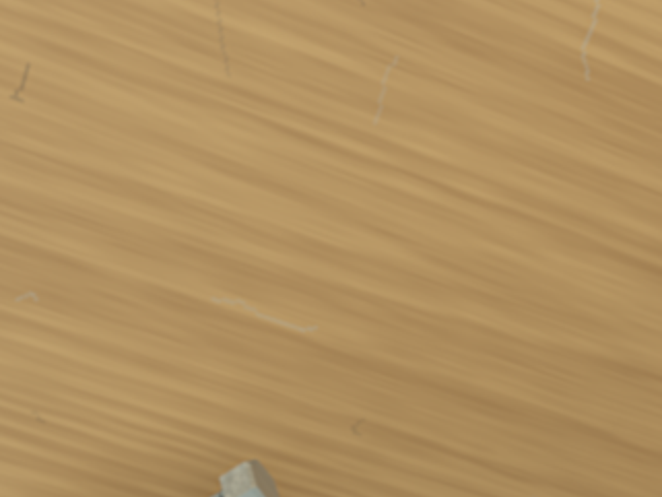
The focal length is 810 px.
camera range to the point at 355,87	10.6 cm
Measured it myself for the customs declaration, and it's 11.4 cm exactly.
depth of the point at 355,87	11.4 cm
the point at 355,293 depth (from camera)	12.2 cm
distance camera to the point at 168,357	12.4 cm
